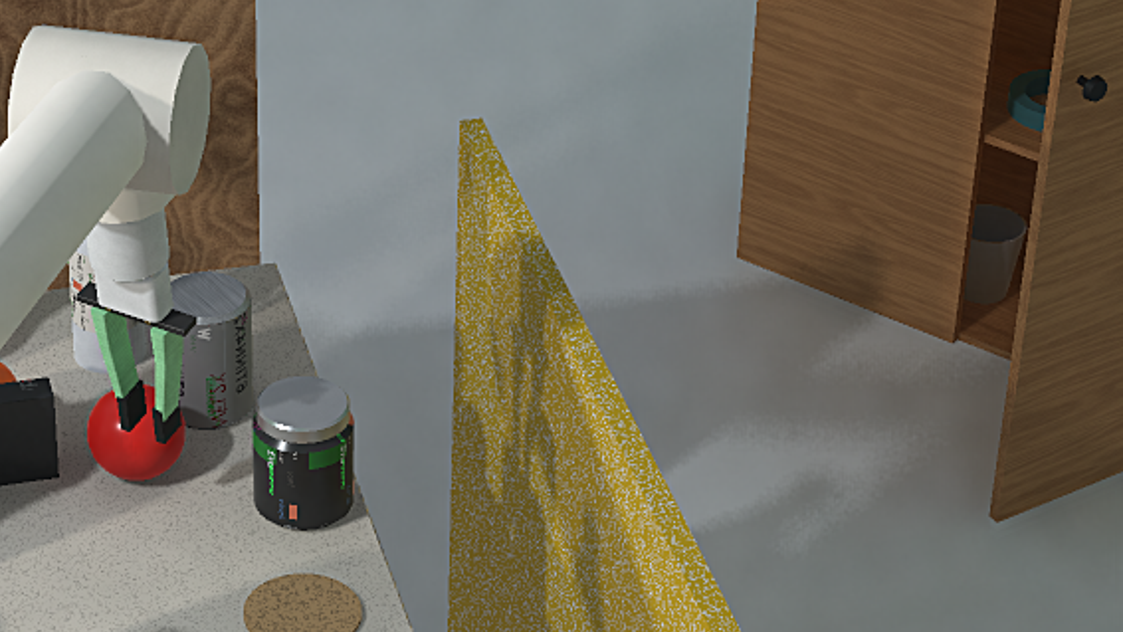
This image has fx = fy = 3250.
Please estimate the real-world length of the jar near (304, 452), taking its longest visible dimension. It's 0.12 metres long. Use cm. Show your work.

True span = 12.0 cm (from the question)
No estimate is needed, so the answer is 12.0 cm.
